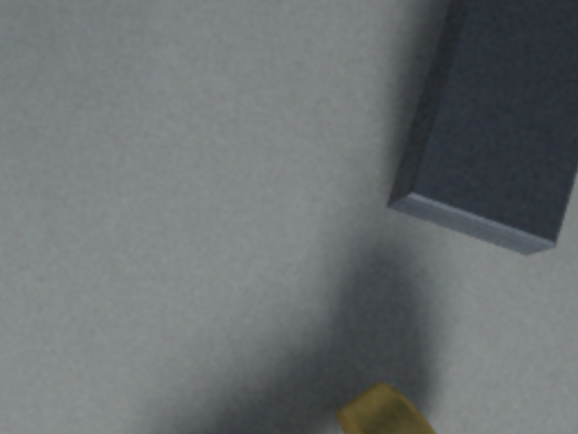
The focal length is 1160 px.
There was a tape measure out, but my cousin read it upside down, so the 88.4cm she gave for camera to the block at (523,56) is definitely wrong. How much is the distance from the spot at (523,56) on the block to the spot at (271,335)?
That's roughly 7.1cm.
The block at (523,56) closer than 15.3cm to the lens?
no
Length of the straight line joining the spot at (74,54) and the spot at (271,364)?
I get 7.1cm.
